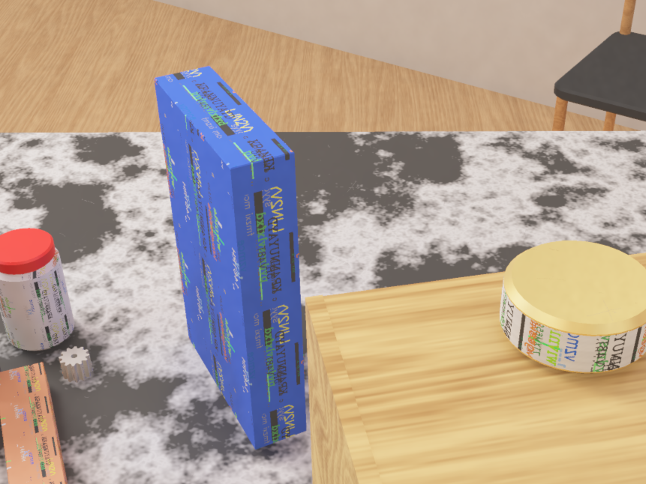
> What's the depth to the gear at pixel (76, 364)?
approx. 955 millimeters
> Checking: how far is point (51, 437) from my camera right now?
approx. 857 millimeters
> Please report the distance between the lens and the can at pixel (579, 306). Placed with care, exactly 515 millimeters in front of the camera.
515 millimeters
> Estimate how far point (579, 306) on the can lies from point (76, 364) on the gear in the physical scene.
approx. 589 millimeters
